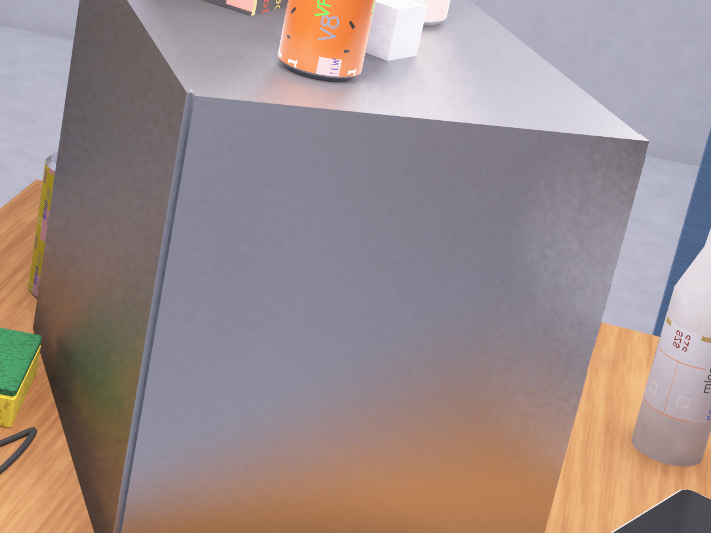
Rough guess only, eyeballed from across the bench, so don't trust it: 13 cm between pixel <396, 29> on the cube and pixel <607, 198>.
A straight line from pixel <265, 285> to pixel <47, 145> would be 291.2 cm long.
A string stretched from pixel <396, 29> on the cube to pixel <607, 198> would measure 17.9 cm.
